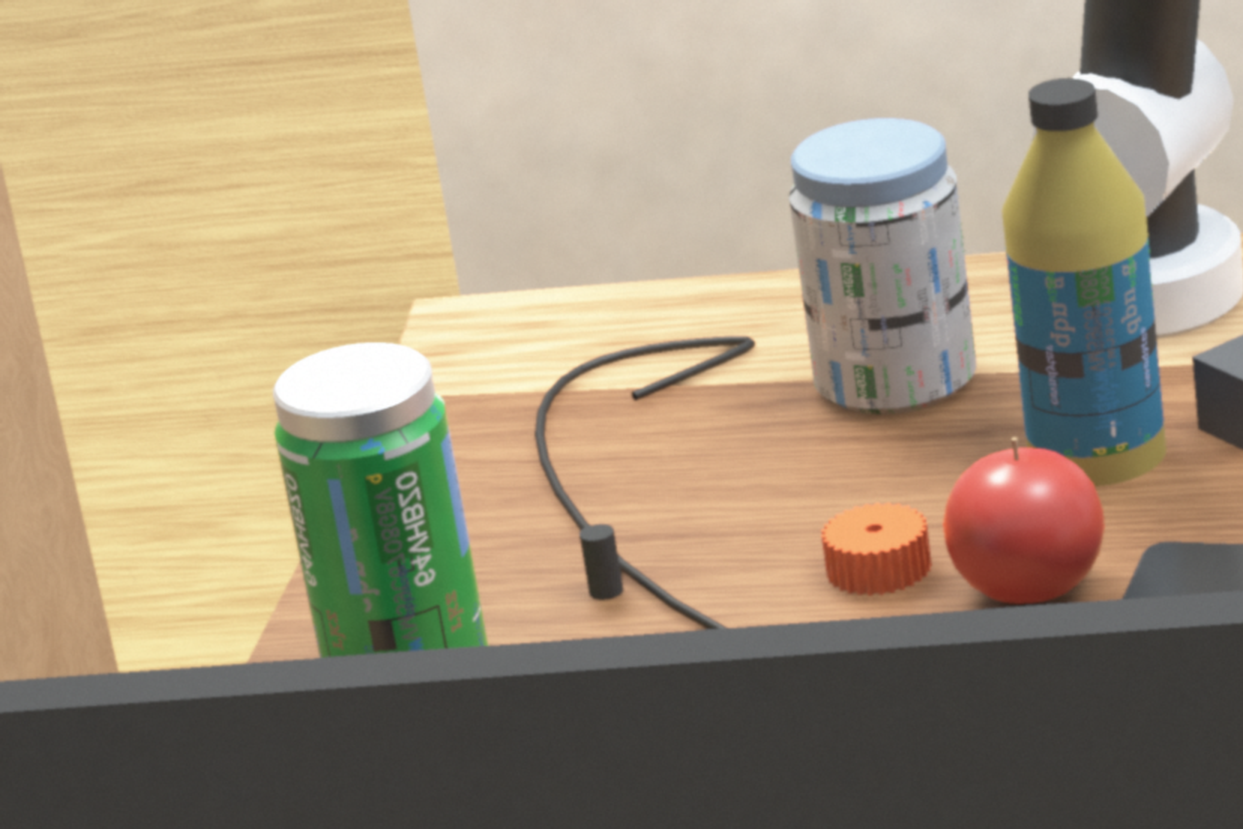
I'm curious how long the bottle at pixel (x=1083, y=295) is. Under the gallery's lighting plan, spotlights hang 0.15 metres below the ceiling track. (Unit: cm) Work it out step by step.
Depth ~ 190.6 cm
Opposite edges: (1060, 78), (1101, 486)
Span in the image = sqrt((1101 - 1060)**2 + (486 - 78)**2) = 410 px
Focal length ~ 4250 px
True span = depth * span in the image / focal length = 190.6 * 410 / 4250 = 18.4 cm
